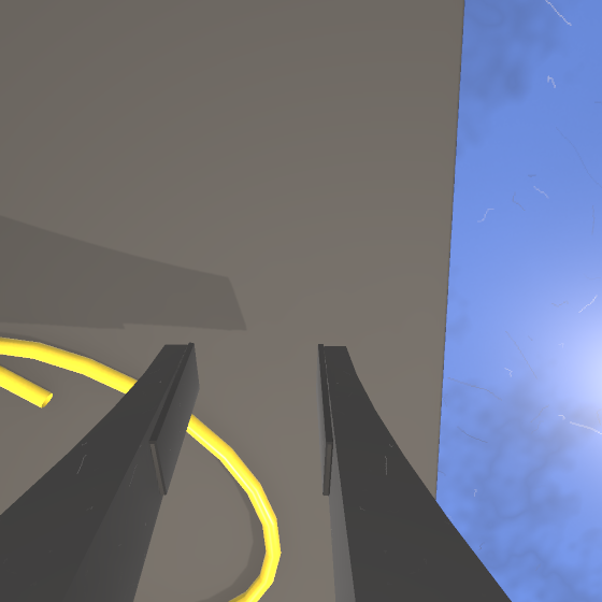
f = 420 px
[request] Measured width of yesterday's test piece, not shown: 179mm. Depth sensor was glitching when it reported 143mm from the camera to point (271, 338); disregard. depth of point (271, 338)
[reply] 141mm.
